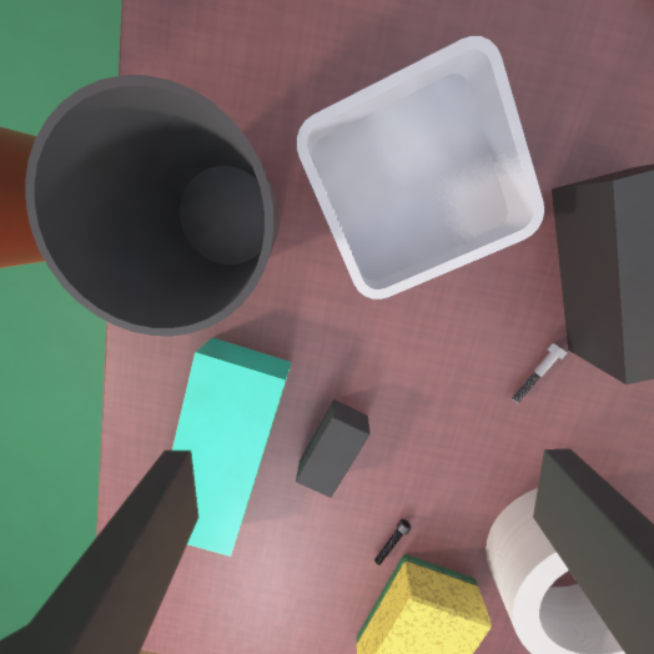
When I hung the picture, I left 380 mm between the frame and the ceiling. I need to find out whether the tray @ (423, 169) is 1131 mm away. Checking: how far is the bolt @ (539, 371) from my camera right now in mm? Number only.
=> 242
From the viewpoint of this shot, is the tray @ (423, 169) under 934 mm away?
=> yep
